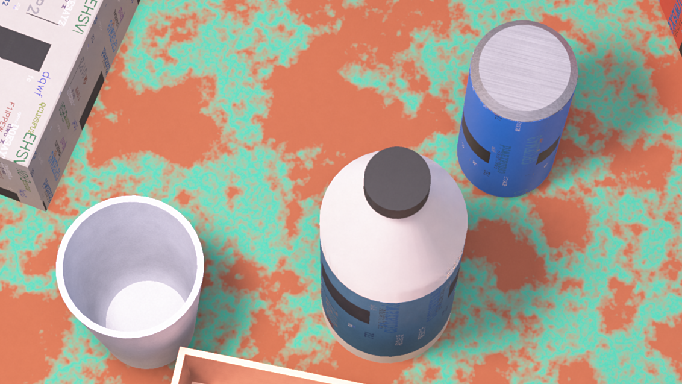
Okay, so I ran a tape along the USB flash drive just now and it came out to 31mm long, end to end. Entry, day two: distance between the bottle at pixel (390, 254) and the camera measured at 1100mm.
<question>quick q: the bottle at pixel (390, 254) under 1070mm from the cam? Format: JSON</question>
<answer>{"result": false}</answer>
